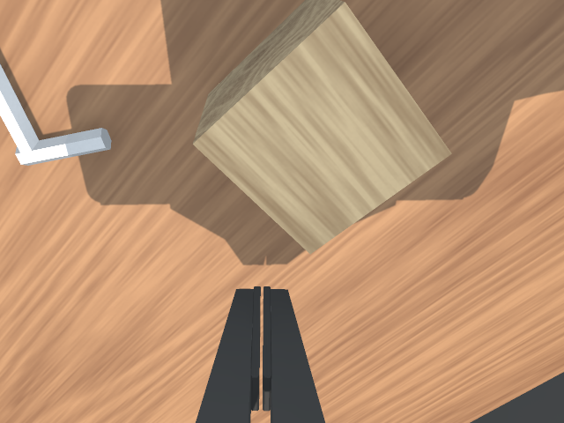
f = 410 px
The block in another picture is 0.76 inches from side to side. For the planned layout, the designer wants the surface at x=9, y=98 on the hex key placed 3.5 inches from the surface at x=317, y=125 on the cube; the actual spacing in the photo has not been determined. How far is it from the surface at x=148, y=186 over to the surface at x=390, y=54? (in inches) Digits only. 2.9
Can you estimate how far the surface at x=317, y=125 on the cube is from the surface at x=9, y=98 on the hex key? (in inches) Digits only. 3
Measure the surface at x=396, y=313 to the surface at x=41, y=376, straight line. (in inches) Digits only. 5.4
